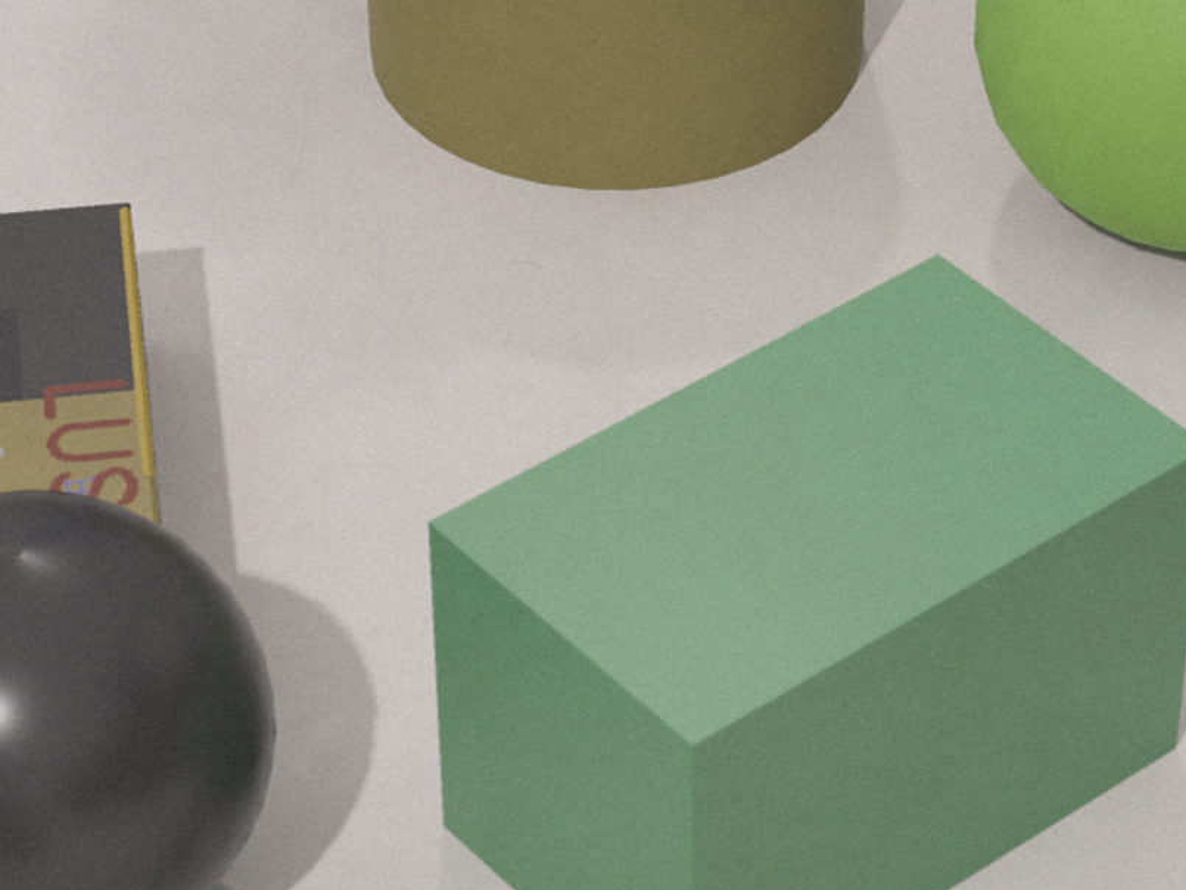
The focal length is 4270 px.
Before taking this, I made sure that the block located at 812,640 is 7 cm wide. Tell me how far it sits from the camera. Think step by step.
Real span = 7.0 cm, as given
Edges: (674, 392), (974, 873)
Apparent span = sqrt((974 - 674)^2 + (873 - 392)^2) = 567 px
Depth = focal length * real span / apparent span = 4270 * 7.0 / 567 = 52.7 cm
